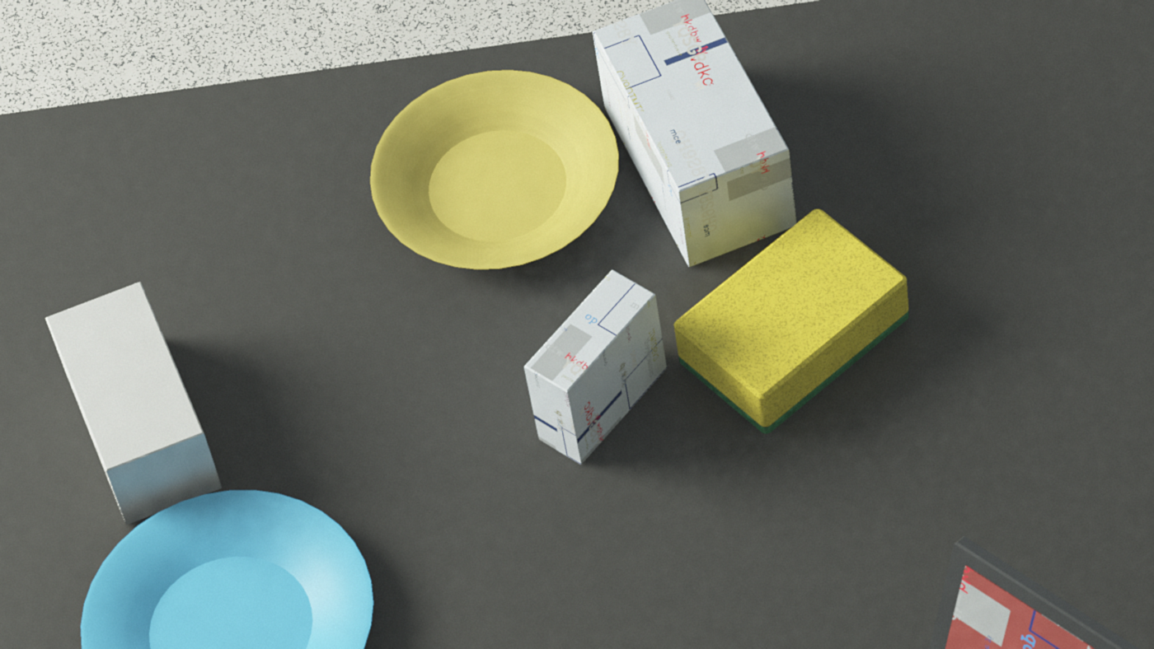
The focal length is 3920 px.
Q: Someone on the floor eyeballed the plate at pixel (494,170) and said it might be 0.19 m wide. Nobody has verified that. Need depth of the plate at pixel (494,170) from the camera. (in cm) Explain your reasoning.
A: Physical span: about 14.5 cm
Edge pixels: (372, 191), (615, 147)
Span in pixels = sqrt((615 - 372)^2 + (191 - 147)^2) = 247 px
Distance from the camera = focal length * physical span / span in pixels = 3920 * 14.5 / 247 = 230.1 cm
